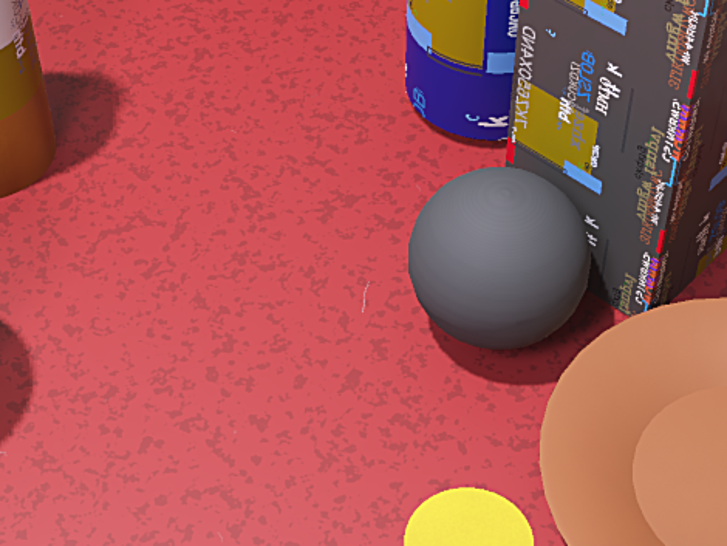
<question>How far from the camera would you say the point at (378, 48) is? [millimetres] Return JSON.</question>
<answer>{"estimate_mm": 678}</answer>
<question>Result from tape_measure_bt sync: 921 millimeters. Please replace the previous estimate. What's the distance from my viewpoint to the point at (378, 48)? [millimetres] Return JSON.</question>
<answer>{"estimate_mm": 921}</answer>
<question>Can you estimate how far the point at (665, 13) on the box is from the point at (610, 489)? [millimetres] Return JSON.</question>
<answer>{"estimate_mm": 219}</answer>
